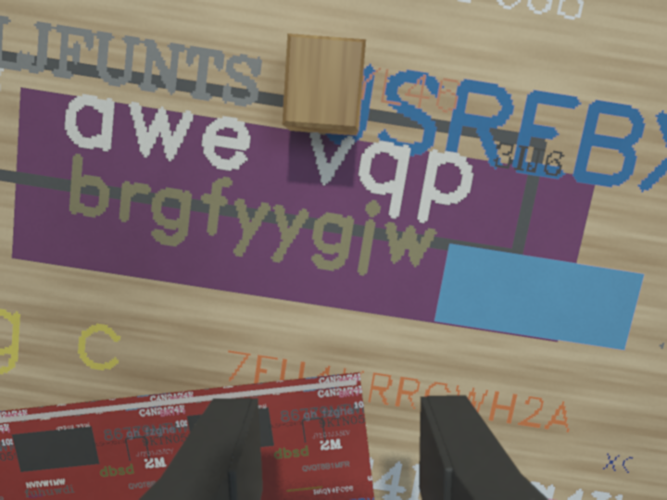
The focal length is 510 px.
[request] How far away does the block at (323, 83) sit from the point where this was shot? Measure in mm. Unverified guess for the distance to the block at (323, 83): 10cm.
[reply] about 124 millimetres
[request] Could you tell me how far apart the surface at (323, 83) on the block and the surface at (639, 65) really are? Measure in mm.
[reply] about 91 millimetres
